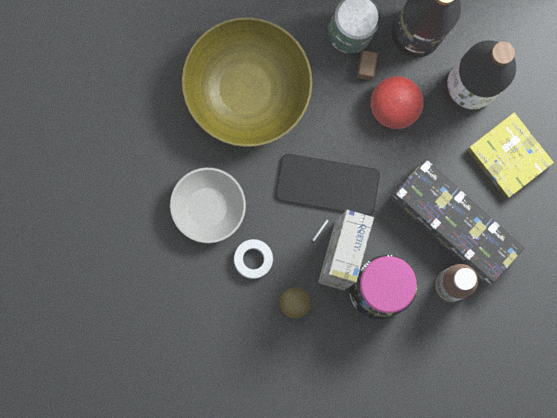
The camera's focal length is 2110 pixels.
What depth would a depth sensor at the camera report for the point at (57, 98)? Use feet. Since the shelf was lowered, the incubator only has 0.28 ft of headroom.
About 10.2 ft
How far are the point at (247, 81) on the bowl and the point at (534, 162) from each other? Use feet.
About 1.4 ft
